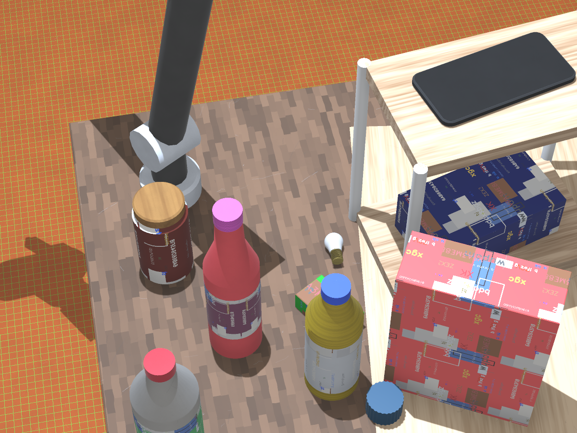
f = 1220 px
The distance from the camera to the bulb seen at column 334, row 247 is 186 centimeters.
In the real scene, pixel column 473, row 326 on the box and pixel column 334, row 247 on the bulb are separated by 36 centimeters, point to point.
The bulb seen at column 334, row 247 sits 186 centimeters from the camera.
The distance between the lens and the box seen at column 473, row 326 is 155 centimeters.
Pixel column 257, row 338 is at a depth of 176 centimeters.
